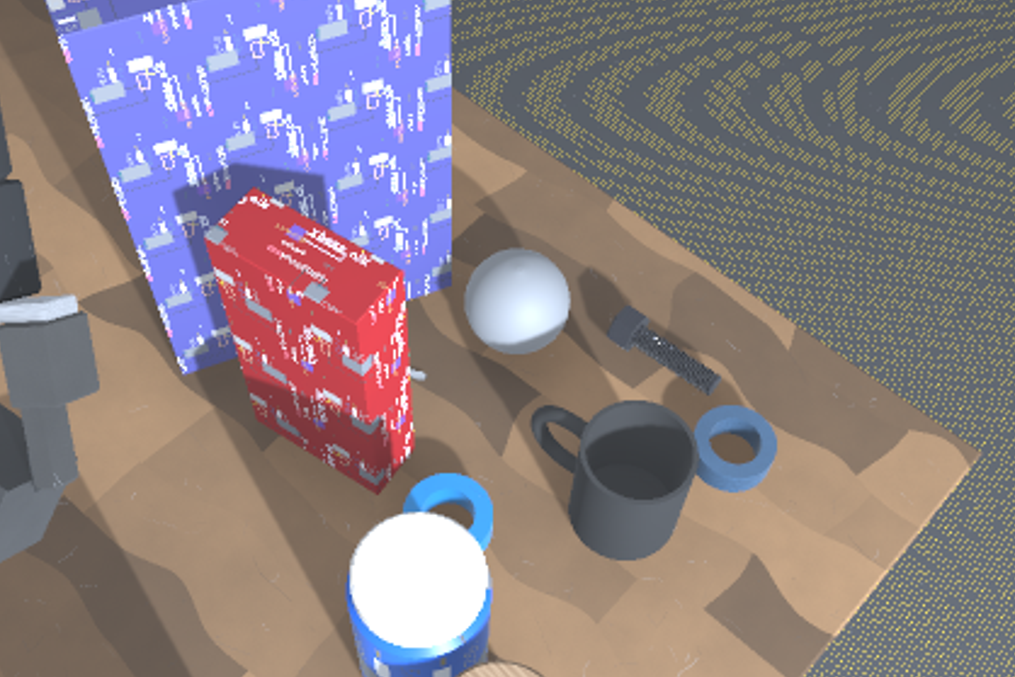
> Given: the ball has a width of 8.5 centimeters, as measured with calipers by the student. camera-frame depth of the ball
97.1 centimeters.
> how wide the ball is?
8.5 centimeters.
